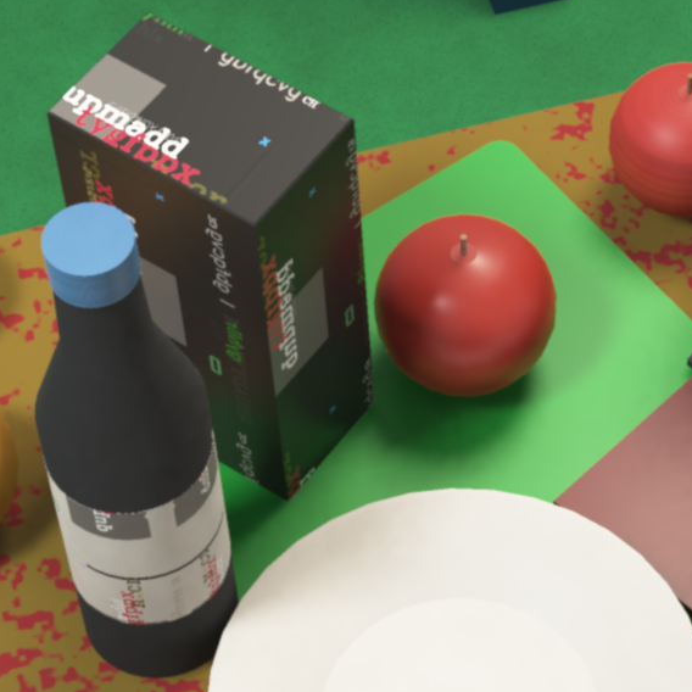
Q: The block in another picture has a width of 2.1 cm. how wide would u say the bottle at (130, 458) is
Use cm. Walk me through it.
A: Depth ~ 99.7 cm
Edges: (44, 459), (210, 420)
Apparent size = sqrt((210 - 44)**2 + (459 - 420)**2) = 171 px
Focal length ~ 2890 px
True size = depth * apparent size / focal length = 99.7 * 171 / 2890 = 5.9 cm
